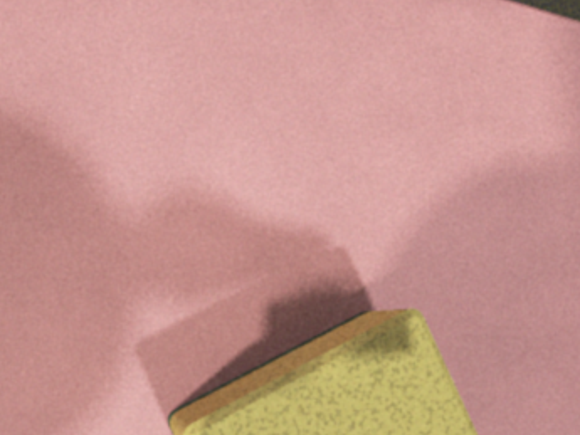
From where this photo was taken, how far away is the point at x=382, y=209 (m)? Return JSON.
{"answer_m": 0.237}
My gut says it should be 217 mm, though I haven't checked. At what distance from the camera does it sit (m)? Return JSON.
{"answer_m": 0.237}
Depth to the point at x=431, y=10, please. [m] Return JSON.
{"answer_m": 0.249}
